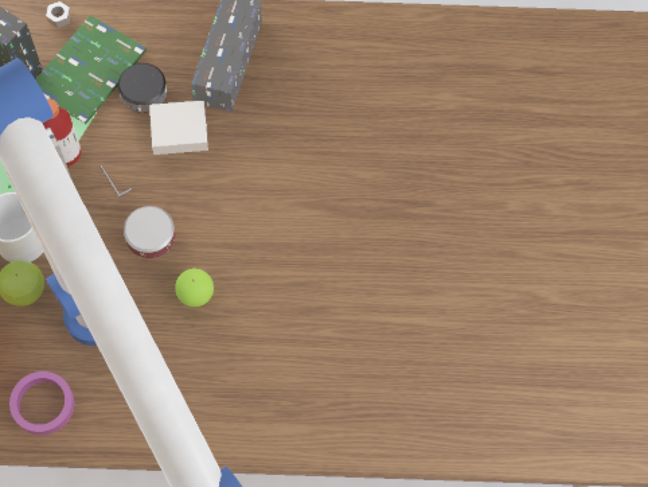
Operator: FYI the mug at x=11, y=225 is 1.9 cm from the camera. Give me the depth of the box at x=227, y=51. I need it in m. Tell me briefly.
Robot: Depth: 2.02 m.
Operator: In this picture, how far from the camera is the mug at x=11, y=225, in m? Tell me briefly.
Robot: Roughly 1.94 m. The 1.9 cm figure must have the wrong number or unit.
